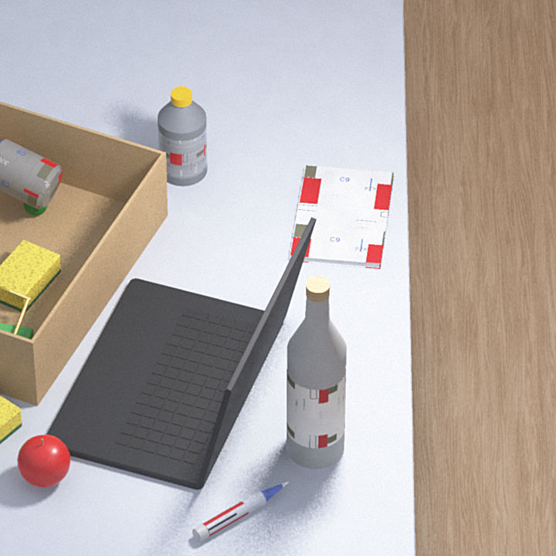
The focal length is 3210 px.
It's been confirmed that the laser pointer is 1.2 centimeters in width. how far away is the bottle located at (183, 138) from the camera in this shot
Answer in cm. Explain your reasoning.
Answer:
Actual size: about 6.7 cm
Edges: (158, 136), (206, 135)
Size in the image = sqrt((206 - 158)^2 + (136 - 135)^2) = 48 px
Distance from the camera = focal length * actual size / size in the image = 3210 * 6.7 / 48 = 448.1 cm
